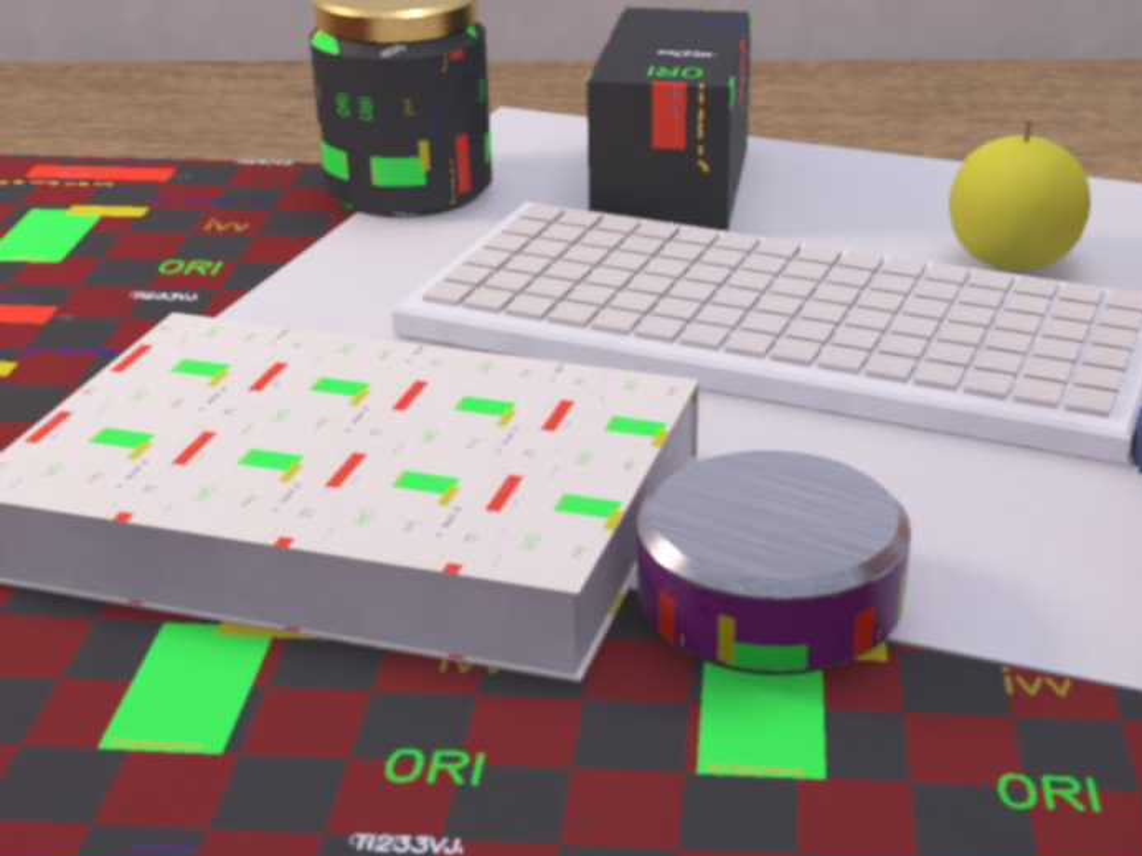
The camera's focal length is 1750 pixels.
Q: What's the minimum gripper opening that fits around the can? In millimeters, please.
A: Close to 82mm.
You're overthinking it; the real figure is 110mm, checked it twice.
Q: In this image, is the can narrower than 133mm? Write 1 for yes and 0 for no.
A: 1
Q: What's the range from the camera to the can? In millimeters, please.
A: That's 694mm.
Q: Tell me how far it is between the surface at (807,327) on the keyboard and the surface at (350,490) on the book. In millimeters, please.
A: Straight line: 298mm.
